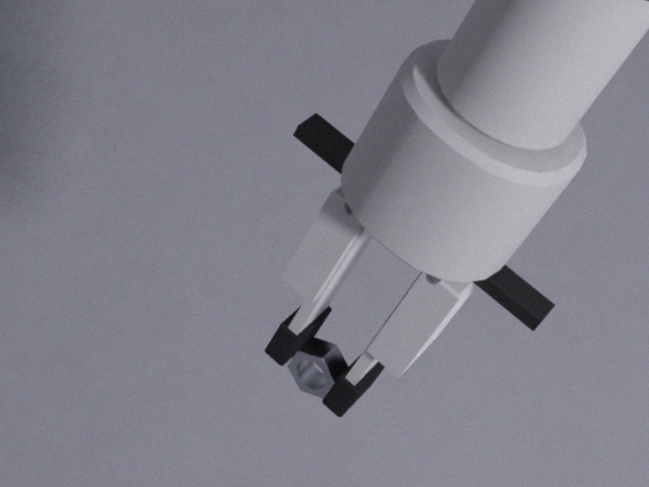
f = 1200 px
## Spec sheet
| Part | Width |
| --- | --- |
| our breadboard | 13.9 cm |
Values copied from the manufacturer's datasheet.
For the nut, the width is 1.8 cm.
